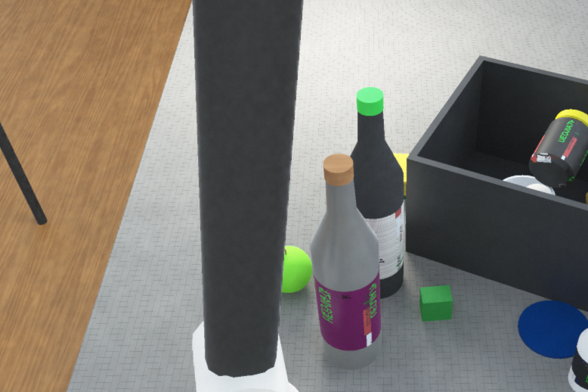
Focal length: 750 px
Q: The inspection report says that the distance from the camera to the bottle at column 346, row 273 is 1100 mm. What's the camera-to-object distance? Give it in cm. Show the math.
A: Distance ≈ 110.0 cm (as stated)
No estimate is needed, so the answer is 110.0 cm.
